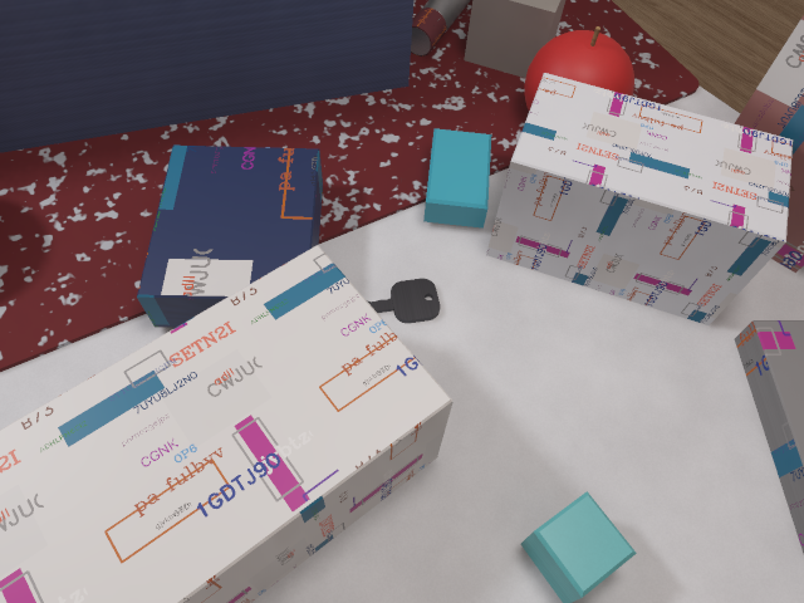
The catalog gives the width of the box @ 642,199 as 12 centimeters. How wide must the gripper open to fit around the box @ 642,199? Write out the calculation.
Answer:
Actual size ≈ 12.0 cm (as stated)
So the width is 12.0 cm.
